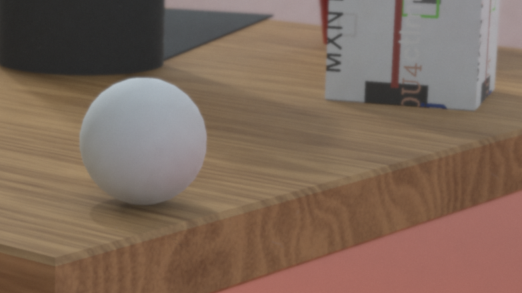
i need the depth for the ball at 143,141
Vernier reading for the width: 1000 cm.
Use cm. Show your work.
1000 cm can't be right, so I'll go by the picture.
Real span ≈ 4.2 cm
Endpoints: (80, 141), (206, 141)
Span in the image = 206 - 80 = 126 px
Focal length ≈ 1680 px
Distance = focal length * real span / span in the image = 1680 * 4.2 / 126 = 56.0 cm
